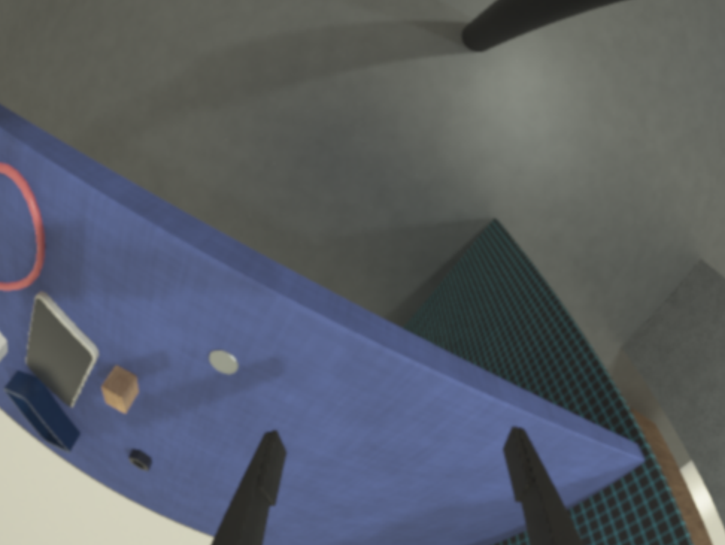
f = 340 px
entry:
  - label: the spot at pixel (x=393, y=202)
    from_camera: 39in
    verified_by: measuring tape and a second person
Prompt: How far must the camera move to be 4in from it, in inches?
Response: 35in

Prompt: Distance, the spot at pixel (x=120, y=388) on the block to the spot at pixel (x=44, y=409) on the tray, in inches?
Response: ~8.1in

